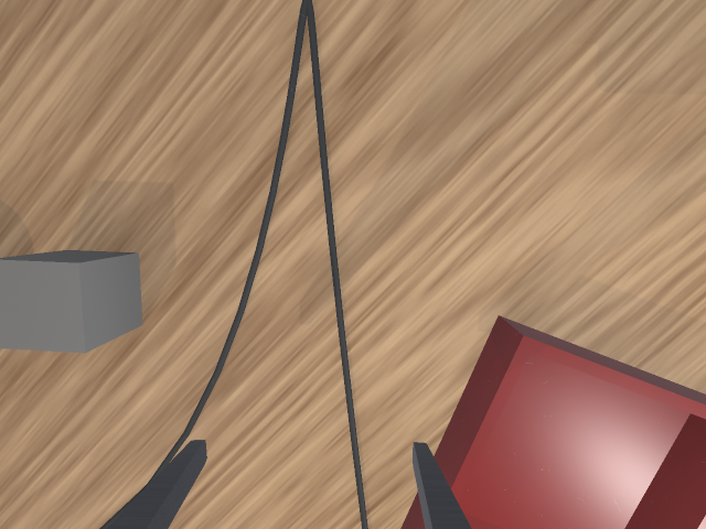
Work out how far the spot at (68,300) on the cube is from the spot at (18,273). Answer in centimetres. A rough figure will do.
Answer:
2 centimetres
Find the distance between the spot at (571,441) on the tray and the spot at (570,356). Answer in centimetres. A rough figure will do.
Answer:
6 centimetres
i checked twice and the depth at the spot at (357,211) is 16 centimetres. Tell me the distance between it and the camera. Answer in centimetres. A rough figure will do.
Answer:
16 centimetres
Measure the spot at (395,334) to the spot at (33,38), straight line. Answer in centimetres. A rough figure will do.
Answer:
21 centimetres
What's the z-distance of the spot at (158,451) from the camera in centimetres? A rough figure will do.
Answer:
18 centimetres
